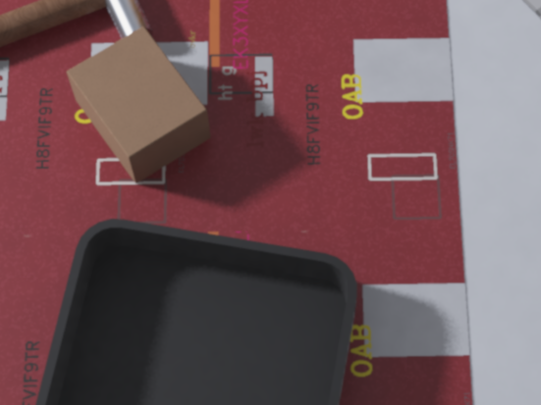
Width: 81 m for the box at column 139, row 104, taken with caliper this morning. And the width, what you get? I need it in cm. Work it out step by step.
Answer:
81 m can't be right, so I'll go by the picture.
Distance ≈ 109.8 cm
Opposite edges: (99, 132), (179, 75)
Size in the image = sqrt((179 - 99)^2 + (132 - 75)^2) = 98 px
Focal length ≈ 1350 px
Actual size = distance * size in the image / focal length = 109.8 * 98 / 1350 = 8.0 cm
